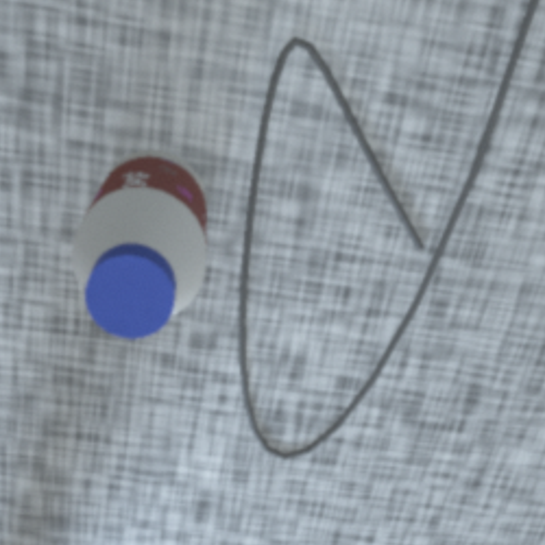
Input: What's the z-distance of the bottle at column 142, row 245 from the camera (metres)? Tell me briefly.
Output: Depth: 0.25 meters.
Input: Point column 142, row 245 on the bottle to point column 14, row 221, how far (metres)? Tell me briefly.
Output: Estimated: 0.132 meters.
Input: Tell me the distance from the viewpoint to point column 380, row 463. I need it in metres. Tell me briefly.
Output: 0.419 meters from the camera.
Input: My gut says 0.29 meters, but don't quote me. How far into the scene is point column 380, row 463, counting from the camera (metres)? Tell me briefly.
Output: Somewhere near 0.419 meters.
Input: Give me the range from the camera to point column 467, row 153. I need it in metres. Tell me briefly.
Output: Estimated at 0.361 meters.
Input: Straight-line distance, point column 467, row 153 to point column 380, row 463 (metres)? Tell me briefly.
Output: Straight line: 0.179 meters.
